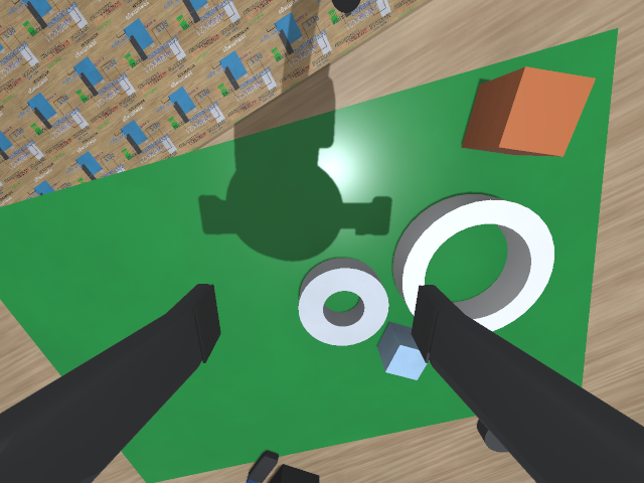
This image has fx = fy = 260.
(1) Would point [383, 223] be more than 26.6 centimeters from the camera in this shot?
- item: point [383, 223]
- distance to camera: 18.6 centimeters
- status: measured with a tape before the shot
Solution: no
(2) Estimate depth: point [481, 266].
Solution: 19.9 centimeters
